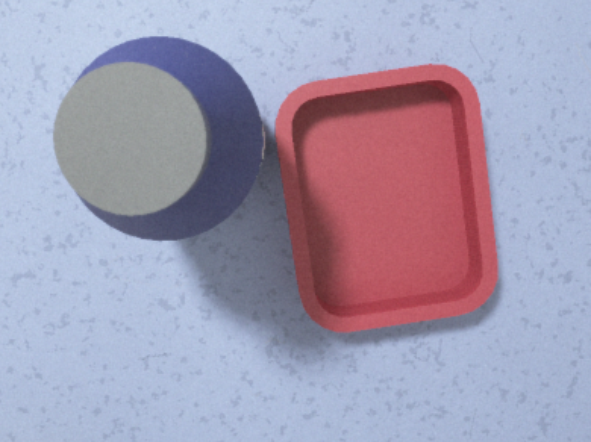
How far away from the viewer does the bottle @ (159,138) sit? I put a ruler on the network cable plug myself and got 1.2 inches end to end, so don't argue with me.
5.1 inches

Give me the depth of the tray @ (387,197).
10.3 inches

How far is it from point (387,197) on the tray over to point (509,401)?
3.9 inches

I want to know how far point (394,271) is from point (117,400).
4.9 inches

